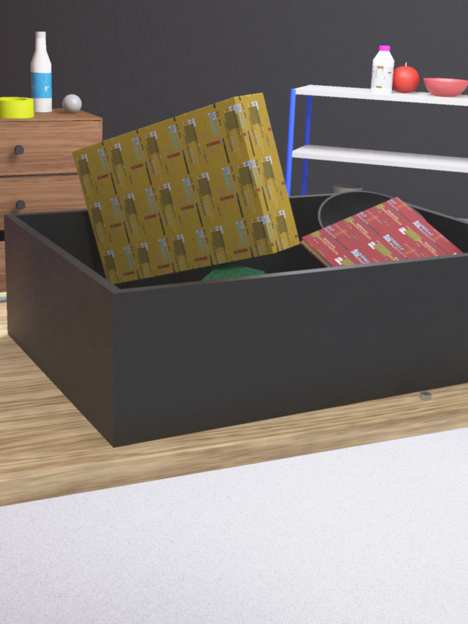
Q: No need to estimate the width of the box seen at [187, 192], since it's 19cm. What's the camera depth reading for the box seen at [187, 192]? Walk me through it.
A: Physical span ≈ 19.0 cm (from the question)
Opposite edges: (166, 119), (203, 267)
Span in the image = sqrt((203 - 166)^2 + (267 - 119)^2) = 153 px
Focal length ≈ 980 px
Depth = focal length * physical span / span in the image = 980 * 19.0 / 153 = 121.7 cm
